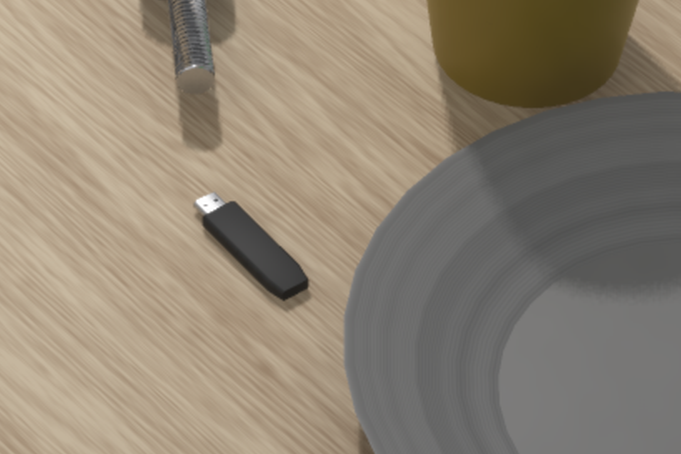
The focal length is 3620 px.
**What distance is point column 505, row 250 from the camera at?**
40.8 inches

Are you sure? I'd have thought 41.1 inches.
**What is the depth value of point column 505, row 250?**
40.8 inches

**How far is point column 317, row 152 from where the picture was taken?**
42.4 inches

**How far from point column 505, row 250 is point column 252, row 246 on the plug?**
2.9 inches

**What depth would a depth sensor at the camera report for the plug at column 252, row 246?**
41 inches

